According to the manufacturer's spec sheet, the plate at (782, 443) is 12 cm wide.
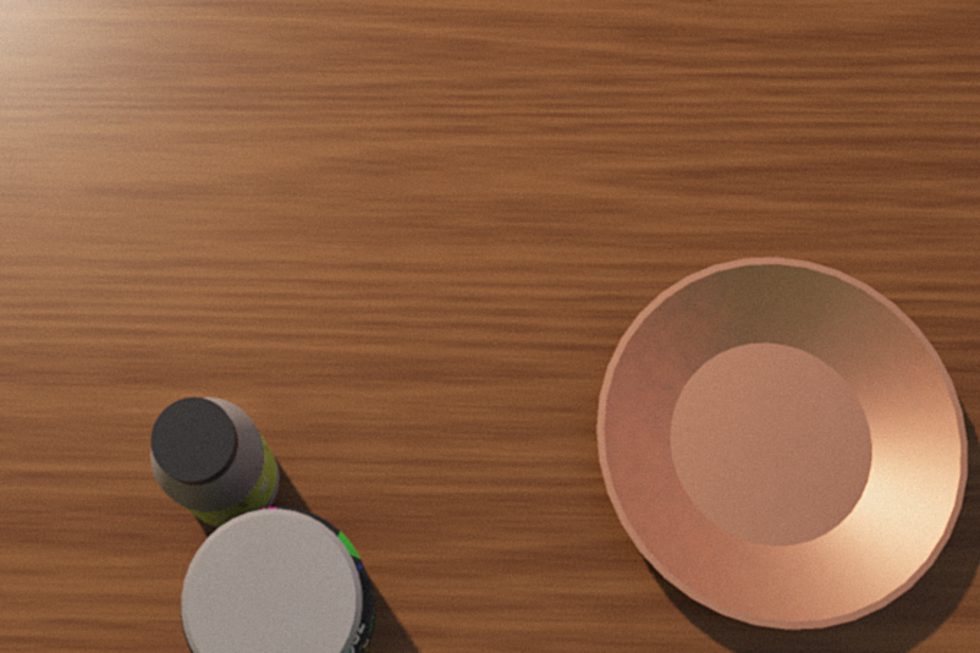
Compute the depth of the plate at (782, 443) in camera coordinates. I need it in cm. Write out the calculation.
Actual size ~ 12.0 cm (given)
Opposite edges: (646, 308), (918, 579)
Apparent size = sqrt((918 - 646)**2 + (579 - 308)**2) = 384 px
Focal length ~ 1520 px
Distance from the camera = focal length * actual size / apparent size = 1520 * 12.0 / 384 = 47.5 cm
